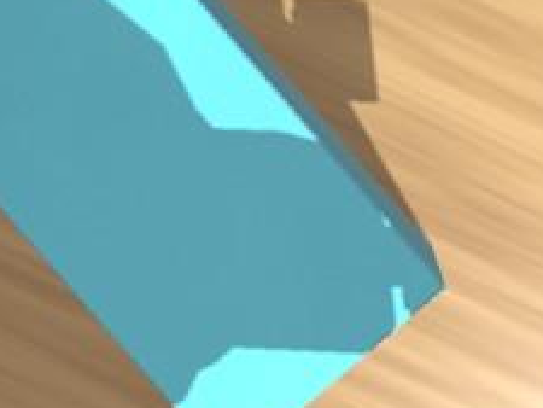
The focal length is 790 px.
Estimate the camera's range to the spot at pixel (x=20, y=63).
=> 0.156 m
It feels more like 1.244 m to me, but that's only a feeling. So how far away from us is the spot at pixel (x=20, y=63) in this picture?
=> 0.156 m
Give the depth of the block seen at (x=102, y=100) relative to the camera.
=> 0.154 m
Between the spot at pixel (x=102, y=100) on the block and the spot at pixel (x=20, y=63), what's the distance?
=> 0.017 m
